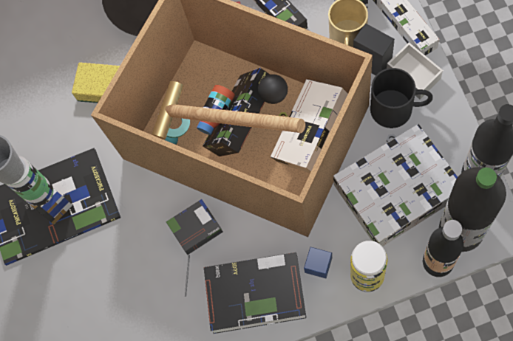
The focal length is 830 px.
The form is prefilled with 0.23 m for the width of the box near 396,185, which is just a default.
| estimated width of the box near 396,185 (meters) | 0.2 |
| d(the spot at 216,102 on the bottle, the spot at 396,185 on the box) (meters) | 0.38 |
